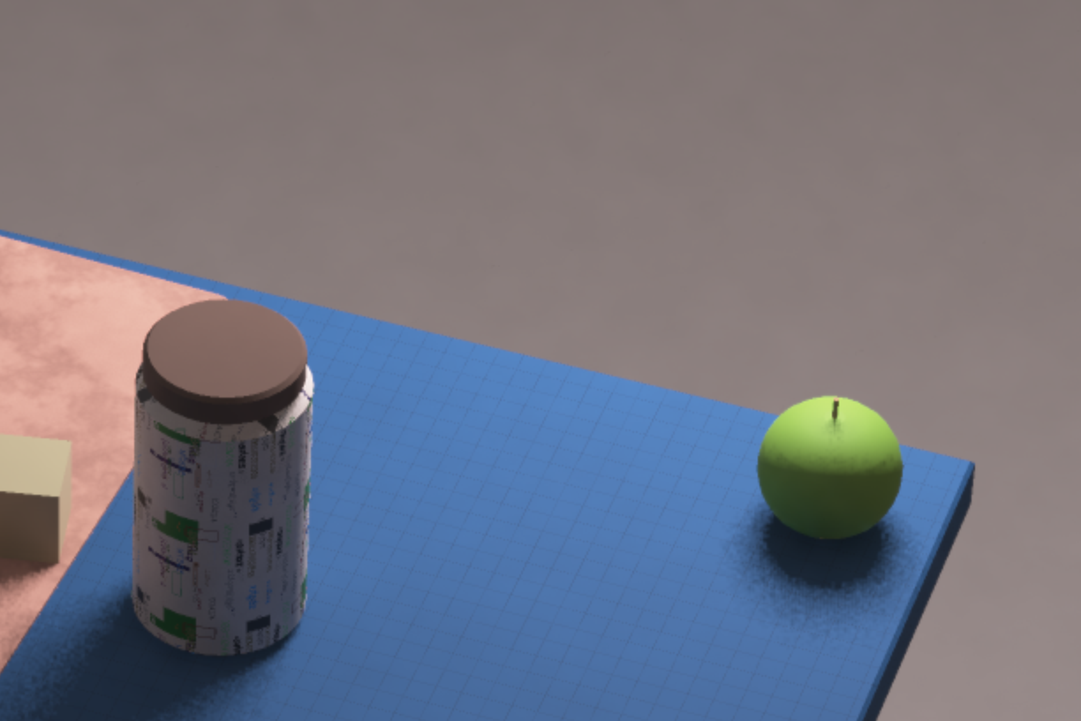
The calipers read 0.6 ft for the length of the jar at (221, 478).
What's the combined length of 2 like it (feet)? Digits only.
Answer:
1.2
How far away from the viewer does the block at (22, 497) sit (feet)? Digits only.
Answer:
12.2
